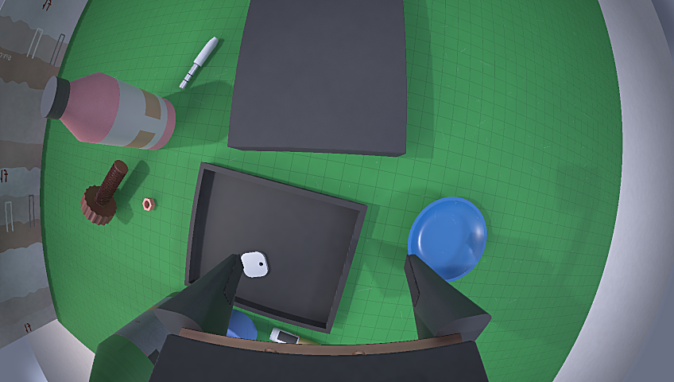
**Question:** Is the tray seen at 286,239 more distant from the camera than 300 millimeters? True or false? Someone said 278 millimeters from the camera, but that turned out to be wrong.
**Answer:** False.

